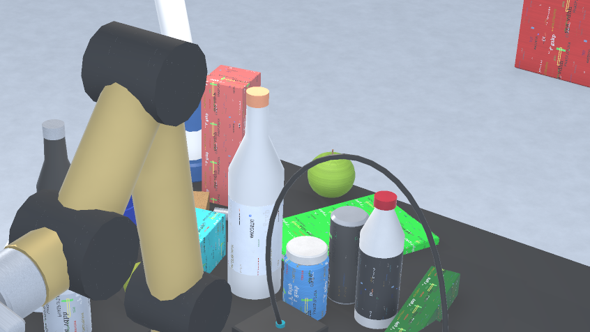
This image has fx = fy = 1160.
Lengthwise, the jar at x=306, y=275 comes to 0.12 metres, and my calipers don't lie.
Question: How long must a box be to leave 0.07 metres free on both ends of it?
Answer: Going by the figure you gave, it's 0.26 metres.

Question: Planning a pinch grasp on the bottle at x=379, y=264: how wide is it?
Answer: 0.07 metres wide.

